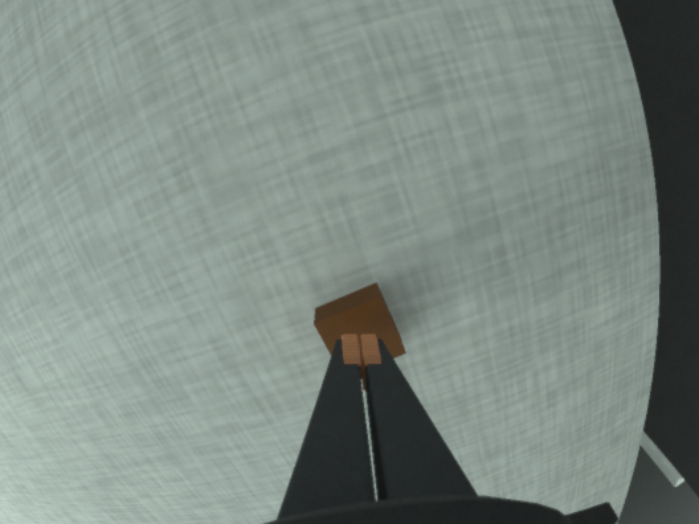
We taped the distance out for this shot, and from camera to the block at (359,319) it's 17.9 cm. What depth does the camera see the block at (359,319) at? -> 17.9 cm
